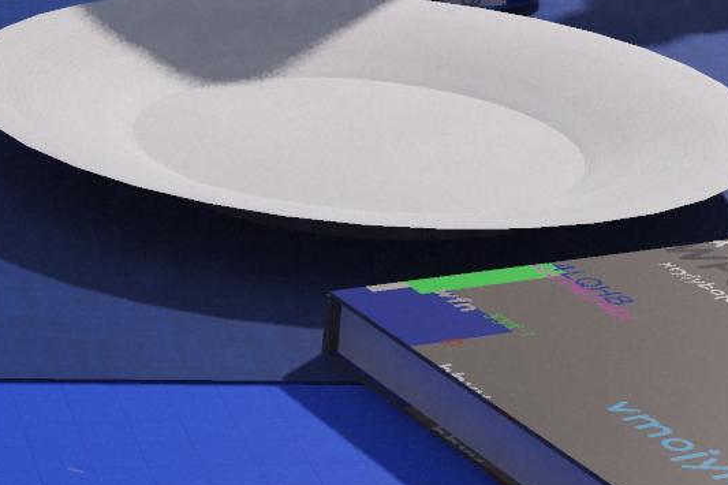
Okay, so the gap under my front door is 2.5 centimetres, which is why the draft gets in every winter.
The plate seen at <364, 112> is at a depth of 62.7 centimetres.
